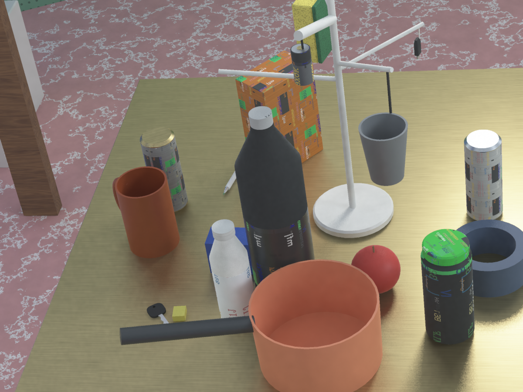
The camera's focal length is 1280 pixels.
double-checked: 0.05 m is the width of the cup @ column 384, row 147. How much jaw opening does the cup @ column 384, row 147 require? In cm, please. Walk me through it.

True size = 5.0 cm, as given
No estimate is needed, so the answer is 5.0 cm.
